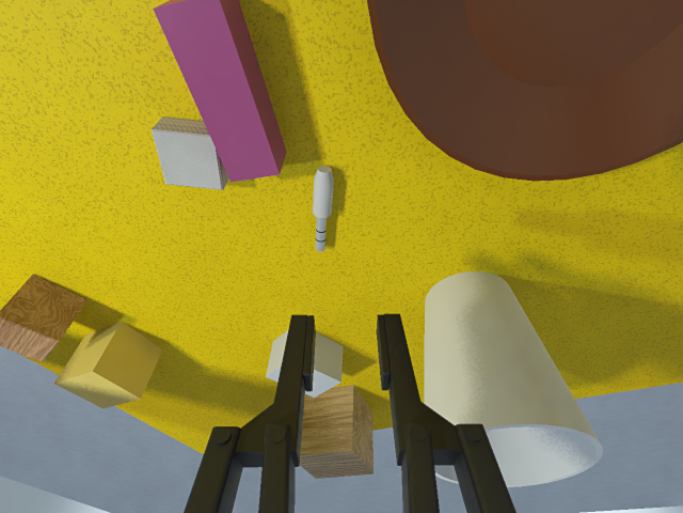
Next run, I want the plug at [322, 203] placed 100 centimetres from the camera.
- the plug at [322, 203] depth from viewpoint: 22 centimetres
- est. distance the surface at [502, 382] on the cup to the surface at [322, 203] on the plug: 13 centimetres
